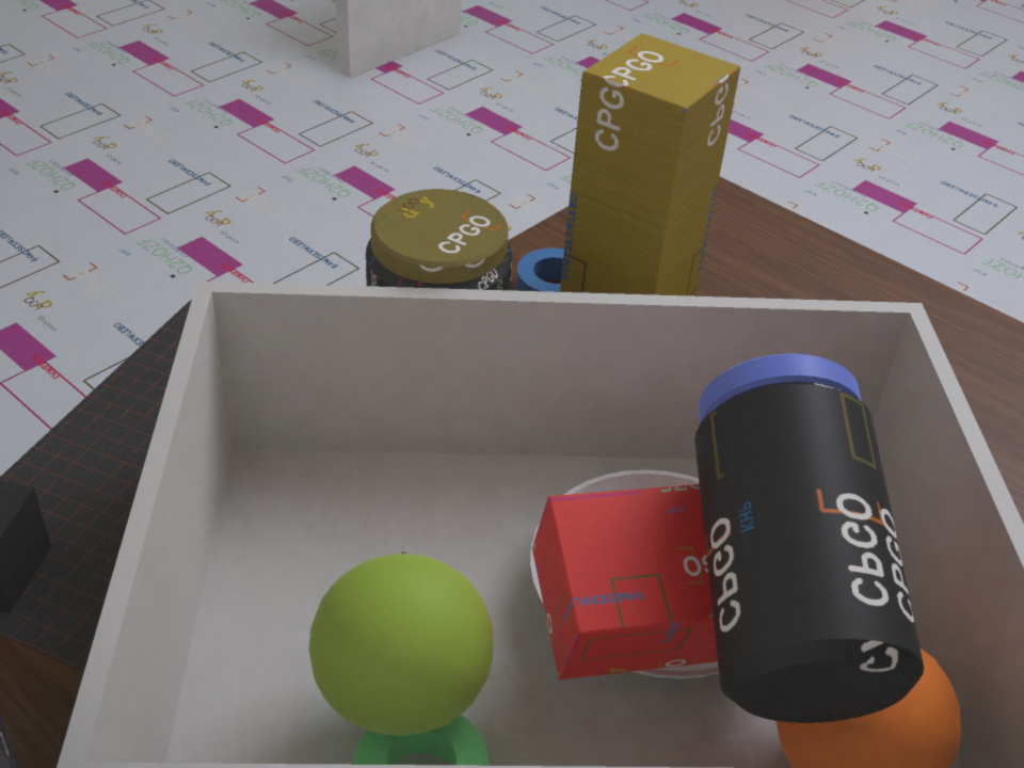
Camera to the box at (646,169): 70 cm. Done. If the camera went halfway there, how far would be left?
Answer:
35 cm
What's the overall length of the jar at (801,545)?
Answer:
15.3 cm
